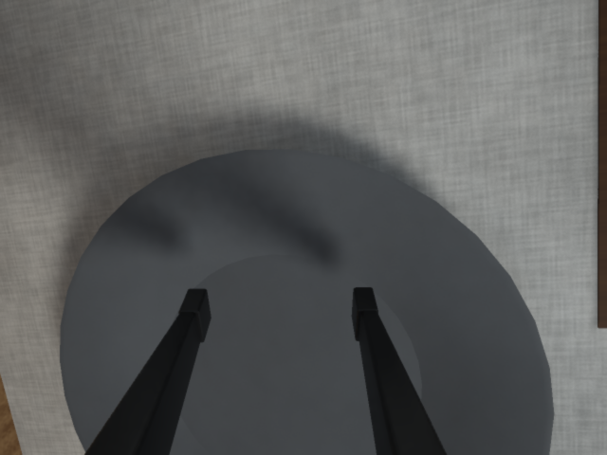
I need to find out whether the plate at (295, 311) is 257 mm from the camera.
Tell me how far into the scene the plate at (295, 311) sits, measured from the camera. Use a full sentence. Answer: In camera coordinates, the plate at (295, 311) has a depth of 192 mm.
